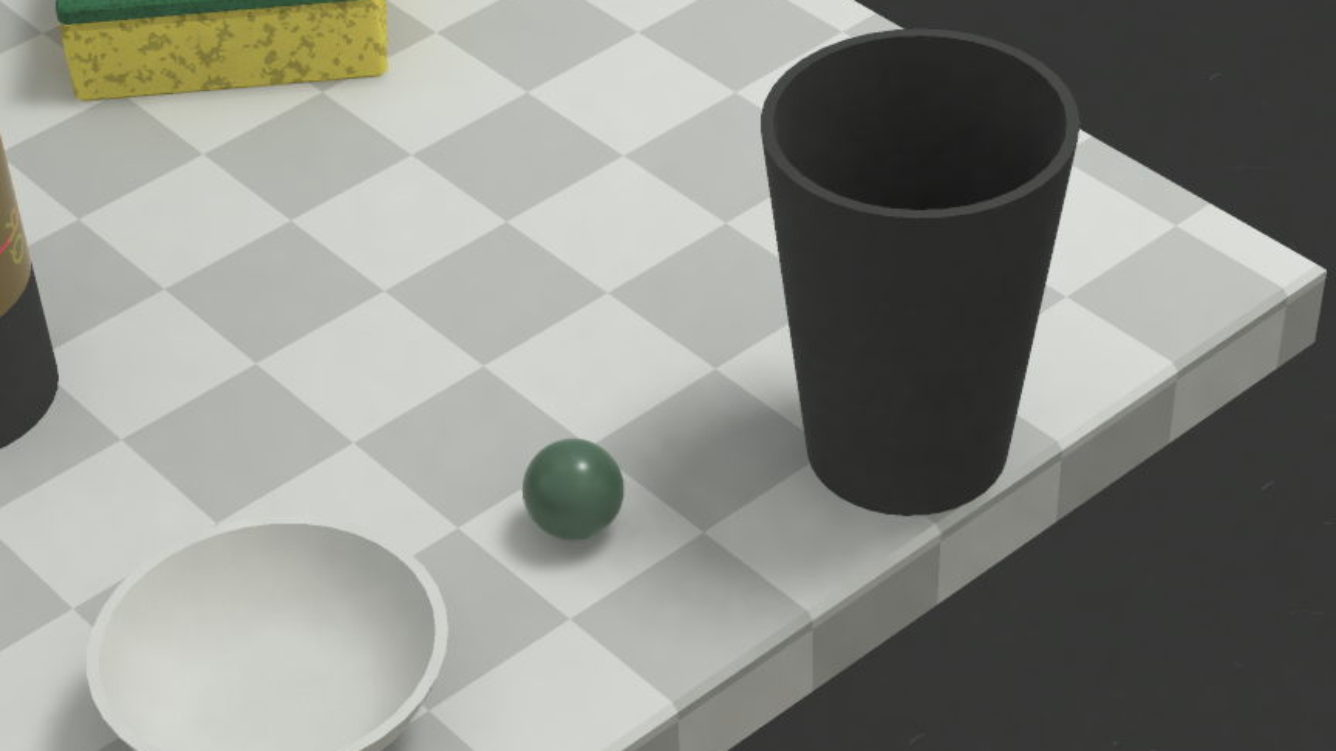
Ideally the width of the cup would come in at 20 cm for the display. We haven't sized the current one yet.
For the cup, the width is 6.5 cm.
